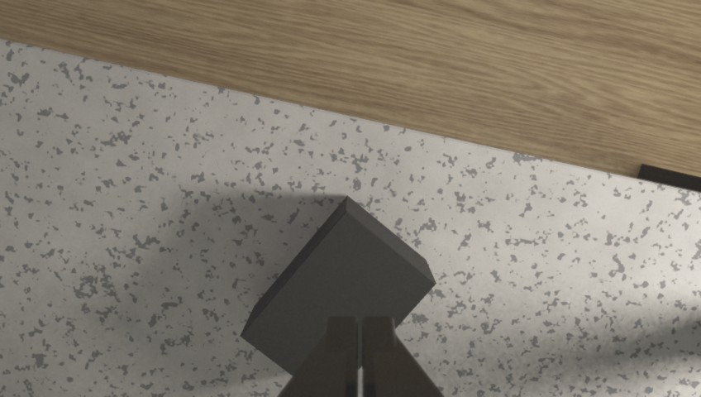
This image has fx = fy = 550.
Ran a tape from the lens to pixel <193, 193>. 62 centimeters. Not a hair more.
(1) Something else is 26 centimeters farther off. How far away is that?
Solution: It works out to 88 centimeters.
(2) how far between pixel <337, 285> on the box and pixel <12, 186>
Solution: I get 38 centimeters.
